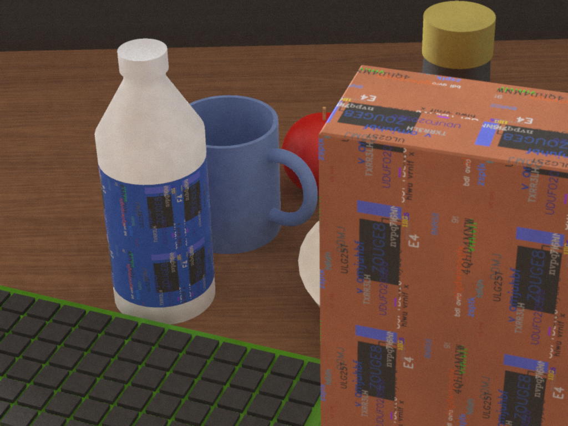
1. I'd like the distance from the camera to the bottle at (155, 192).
approximately 78.5 cm
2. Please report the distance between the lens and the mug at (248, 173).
approximately 87.5 cm
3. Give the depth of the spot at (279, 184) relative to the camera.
approximately 91.4 cm
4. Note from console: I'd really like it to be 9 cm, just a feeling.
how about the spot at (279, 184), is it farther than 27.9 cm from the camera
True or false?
true
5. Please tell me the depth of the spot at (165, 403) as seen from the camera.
approximately 75.5 cm
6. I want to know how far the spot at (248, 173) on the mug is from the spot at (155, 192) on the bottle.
approximately 10.7 cm
